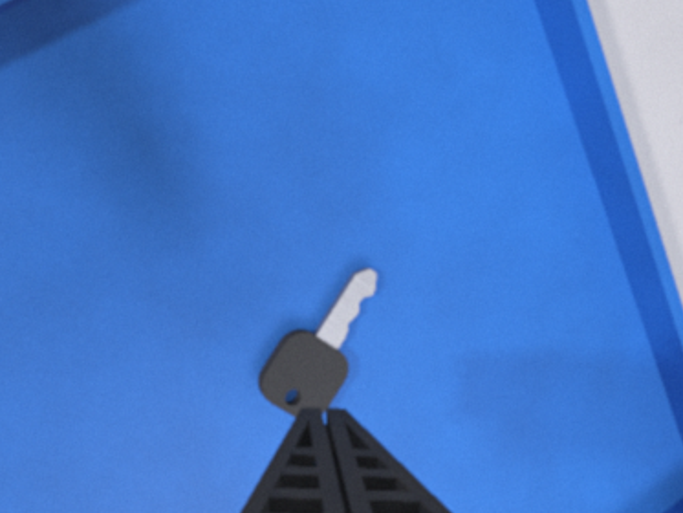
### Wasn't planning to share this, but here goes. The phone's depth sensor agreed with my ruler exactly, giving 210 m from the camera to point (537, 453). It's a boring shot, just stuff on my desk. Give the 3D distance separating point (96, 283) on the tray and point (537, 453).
Somewhere around 127 millimeters.

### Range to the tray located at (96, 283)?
It's roughly 152 millimeters from the lens.

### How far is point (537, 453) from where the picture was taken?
That 210 m doesn't fit this picture. I'd estimate 210 millimeters.

